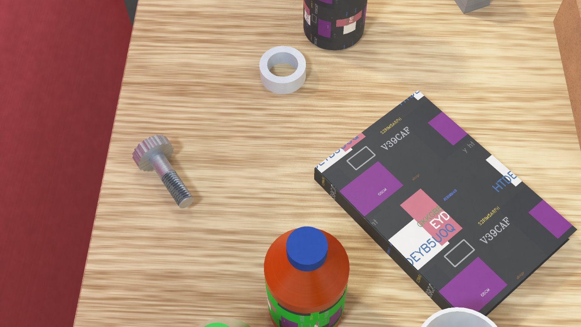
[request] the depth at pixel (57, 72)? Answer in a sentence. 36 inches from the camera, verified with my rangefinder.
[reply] That's 36 inches.
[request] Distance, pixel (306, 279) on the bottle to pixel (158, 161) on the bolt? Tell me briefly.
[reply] 7 inches
